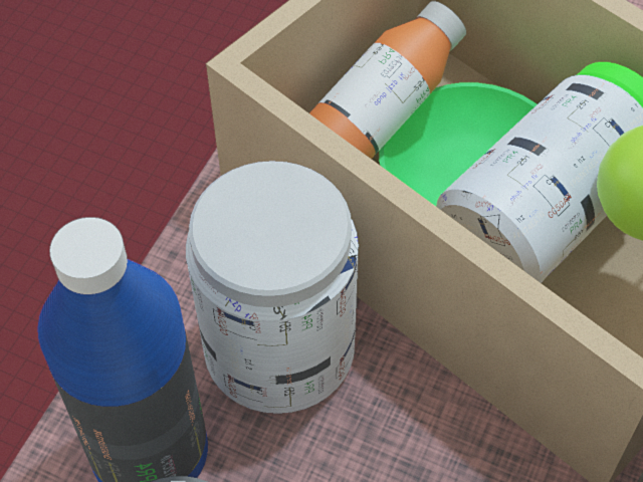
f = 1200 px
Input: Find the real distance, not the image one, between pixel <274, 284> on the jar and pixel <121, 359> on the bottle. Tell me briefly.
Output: 88 mm
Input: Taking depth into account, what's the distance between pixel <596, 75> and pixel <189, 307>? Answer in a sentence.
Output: It comes to 276 mm.
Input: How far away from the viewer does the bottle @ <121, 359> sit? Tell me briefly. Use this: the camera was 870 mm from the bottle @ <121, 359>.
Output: 870 mm.
